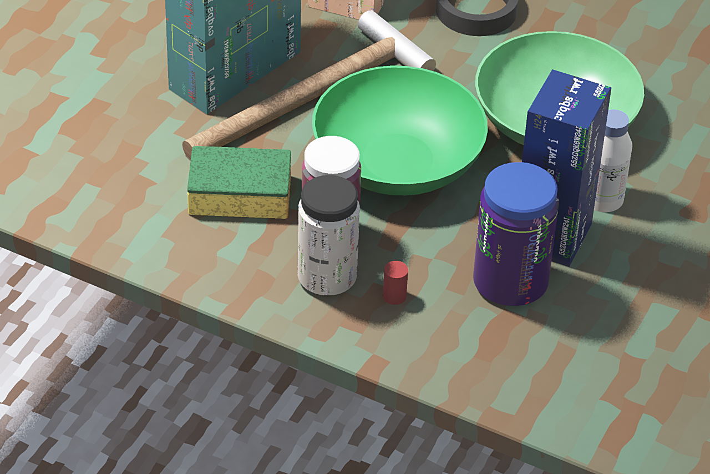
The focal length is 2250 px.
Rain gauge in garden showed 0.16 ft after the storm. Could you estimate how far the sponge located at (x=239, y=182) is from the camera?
7.9 ft.

